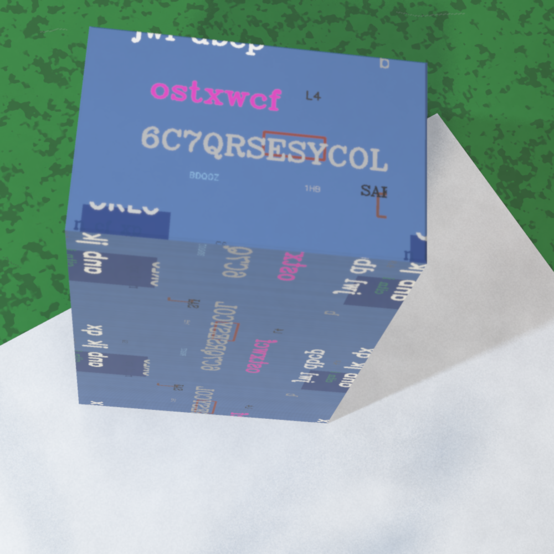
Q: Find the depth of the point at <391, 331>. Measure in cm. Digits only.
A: 49.1
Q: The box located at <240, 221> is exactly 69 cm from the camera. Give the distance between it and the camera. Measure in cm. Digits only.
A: 69
